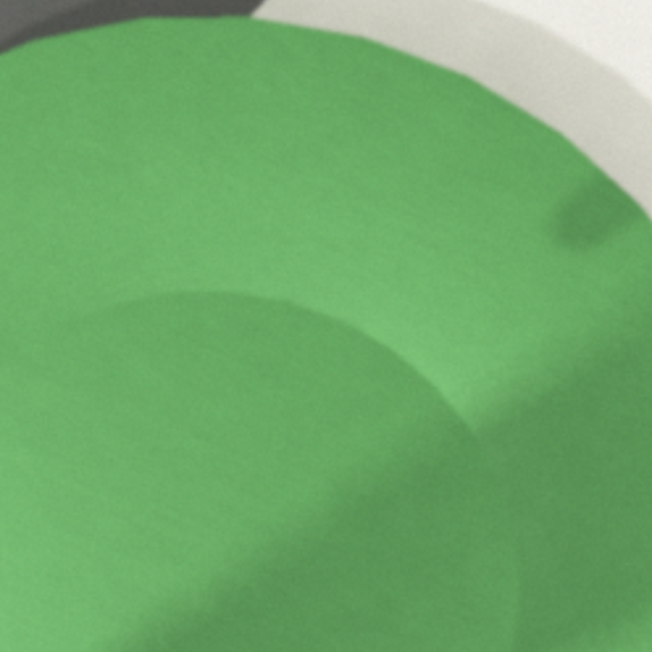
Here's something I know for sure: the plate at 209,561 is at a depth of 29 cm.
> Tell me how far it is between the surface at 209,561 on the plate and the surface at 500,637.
The direct distance between the surface at 209,561 on the plate and the surface at 500,637 works out to 8.6 cm.
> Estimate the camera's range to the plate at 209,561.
The camera sees the plate at 209,561 at a depth of 29 cm.
